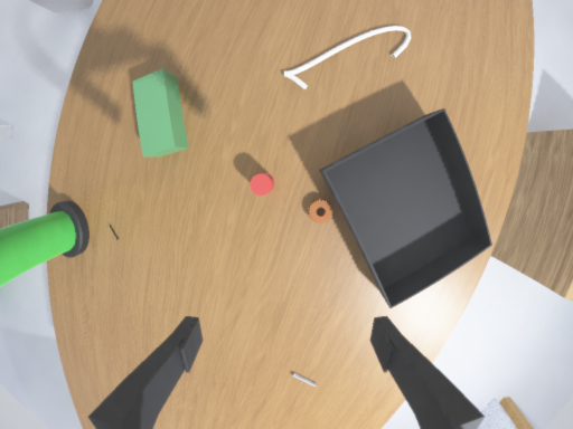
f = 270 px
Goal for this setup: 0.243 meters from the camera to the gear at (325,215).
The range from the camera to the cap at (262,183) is 0.281 meters.
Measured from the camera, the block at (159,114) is 0.264 meters away.
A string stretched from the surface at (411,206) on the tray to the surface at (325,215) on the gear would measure 0.11 meters.
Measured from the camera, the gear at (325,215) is 0.305 meters away.
